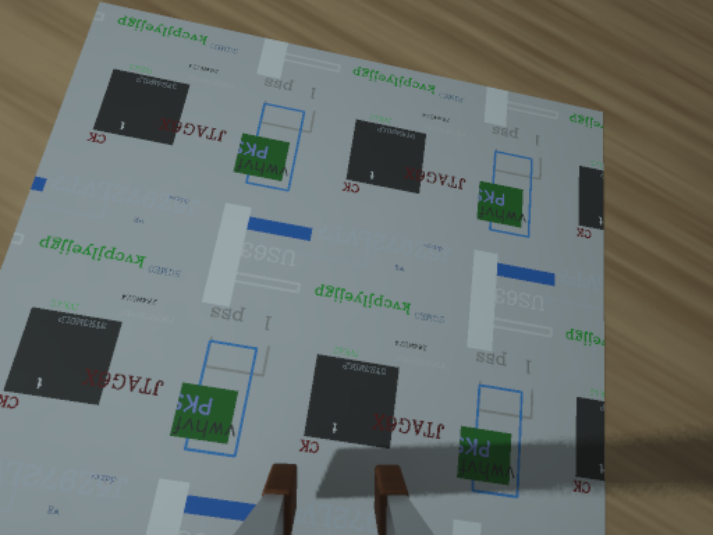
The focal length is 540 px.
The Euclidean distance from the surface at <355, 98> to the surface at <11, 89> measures 12.6cm.
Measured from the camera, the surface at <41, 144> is 18.9cm away.
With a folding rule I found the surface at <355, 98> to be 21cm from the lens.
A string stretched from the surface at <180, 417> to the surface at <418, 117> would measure 14cm.
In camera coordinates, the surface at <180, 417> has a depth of 16.7cm.
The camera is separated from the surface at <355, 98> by 21cm.
